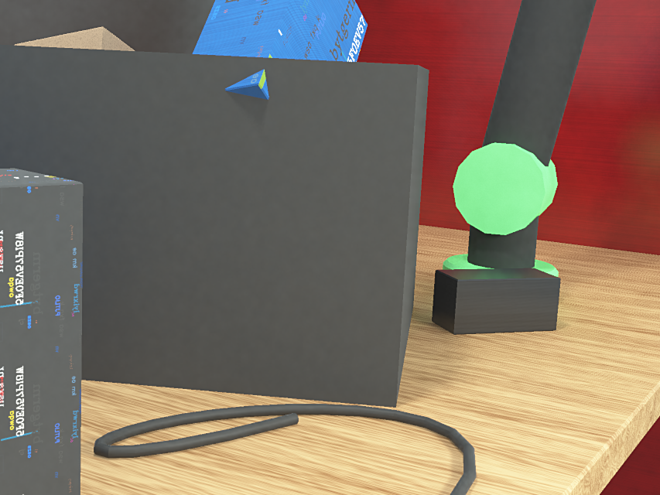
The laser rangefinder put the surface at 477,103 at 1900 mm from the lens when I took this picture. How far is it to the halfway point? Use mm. 950 mm
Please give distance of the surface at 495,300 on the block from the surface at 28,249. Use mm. 684 mm
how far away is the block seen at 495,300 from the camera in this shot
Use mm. 1149 mm
